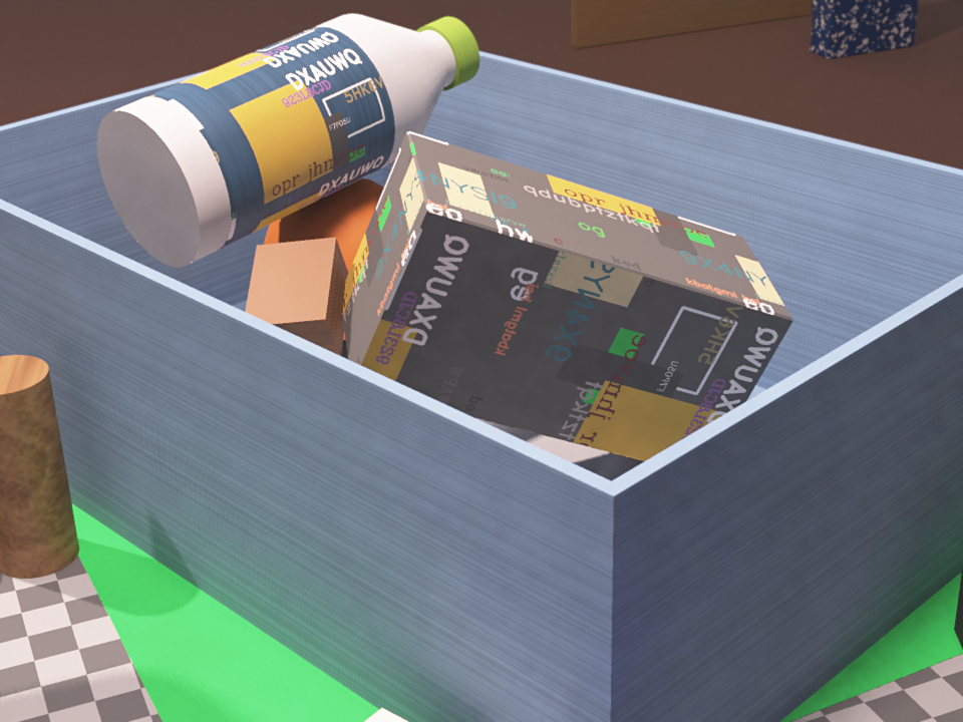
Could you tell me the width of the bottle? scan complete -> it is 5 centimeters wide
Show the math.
Actual span ≈ 5.0 cm (as stated)
Answer: 5.0 cm
